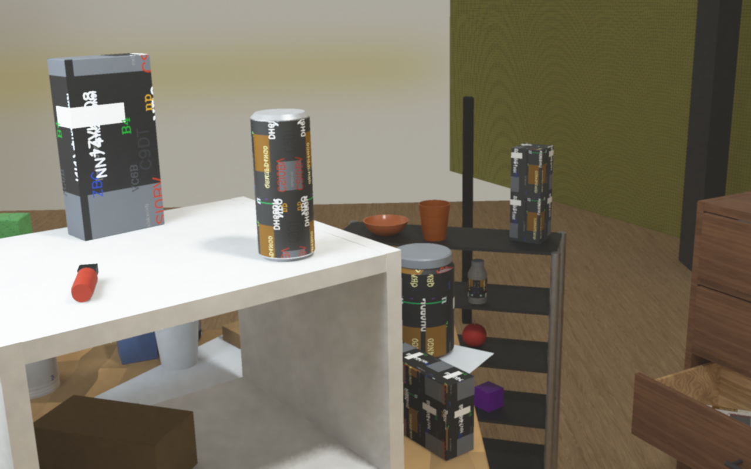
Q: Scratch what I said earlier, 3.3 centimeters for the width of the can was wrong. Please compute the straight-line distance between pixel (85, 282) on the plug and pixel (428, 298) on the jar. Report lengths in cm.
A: 55.5
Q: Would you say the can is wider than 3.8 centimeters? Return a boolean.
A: True
